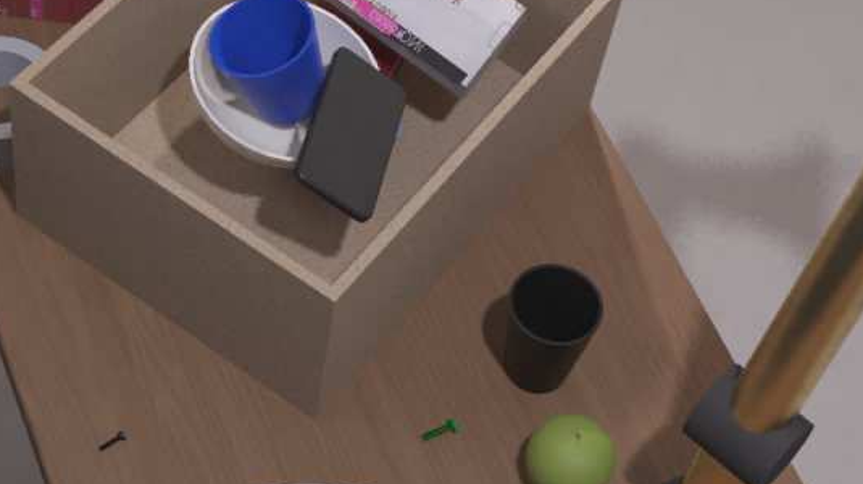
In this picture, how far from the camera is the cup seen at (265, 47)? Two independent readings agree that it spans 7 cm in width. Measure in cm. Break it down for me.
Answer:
Physical size ≈ 7.0 cm (from the question)
Edges: (235, 4), (317, 97)
Size in pixels = √((317 − 235)² + (97 − 4)²) = 124 px
Focal length ≈ 2040 px
Distance = focal length × physical size / size in pixels = 2040 × 7.0 / 124 = 115.2 cm
